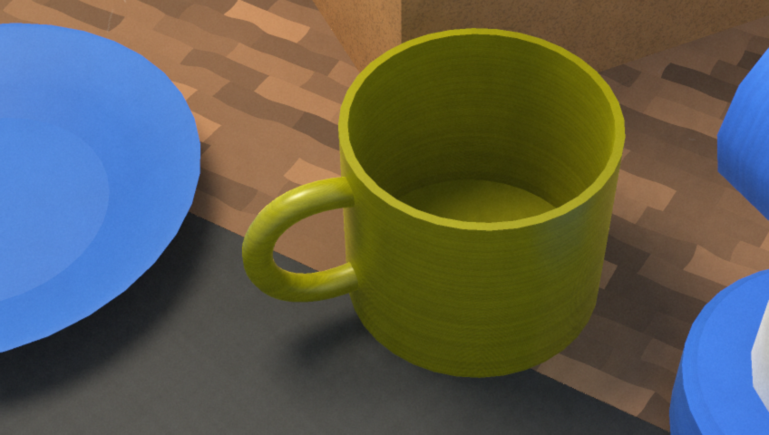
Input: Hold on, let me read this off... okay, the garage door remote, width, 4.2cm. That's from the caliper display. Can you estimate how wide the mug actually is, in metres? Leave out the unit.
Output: 0.097
